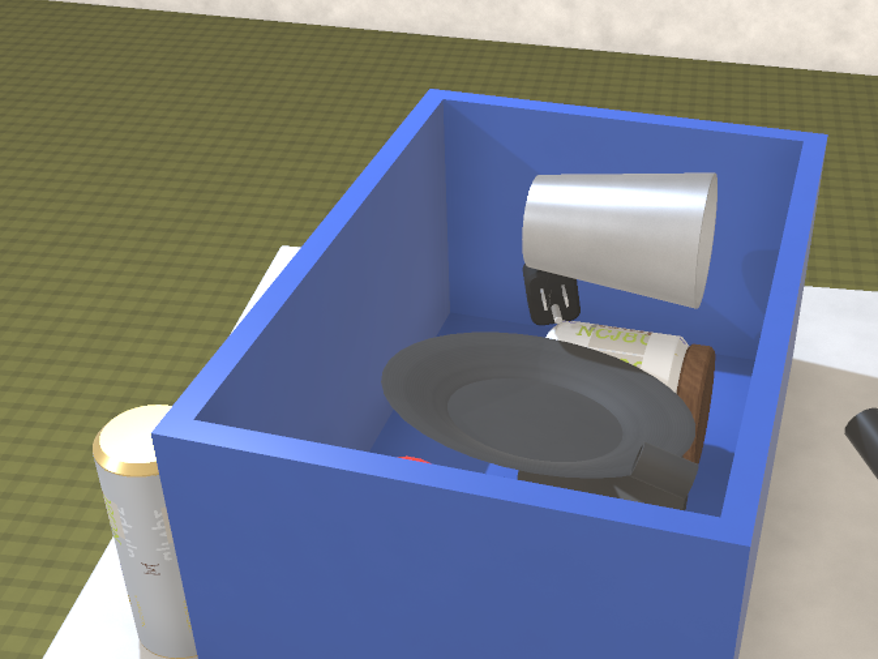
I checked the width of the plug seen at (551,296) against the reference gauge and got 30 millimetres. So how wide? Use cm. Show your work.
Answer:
Actual size ≈ 3.0 cm, as given
Answer: 3.0 cm
